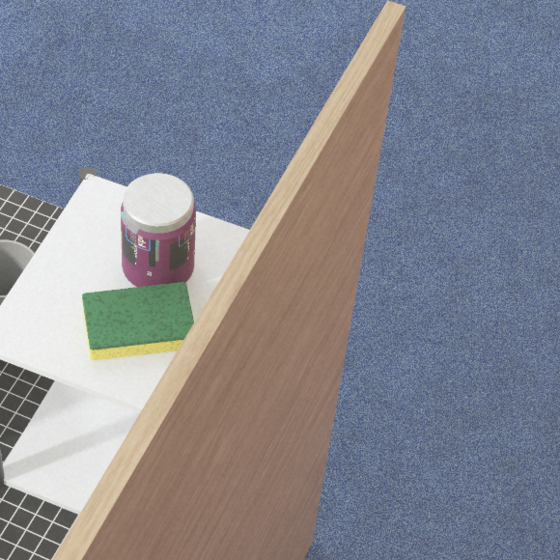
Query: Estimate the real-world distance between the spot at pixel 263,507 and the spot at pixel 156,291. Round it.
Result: 0.4 m
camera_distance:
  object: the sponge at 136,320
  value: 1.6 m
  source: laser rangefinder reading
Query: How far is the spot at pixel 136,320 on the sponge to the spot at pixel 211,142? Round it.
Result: 1.5 m
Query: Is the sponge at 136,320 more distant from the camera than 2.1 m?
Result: No
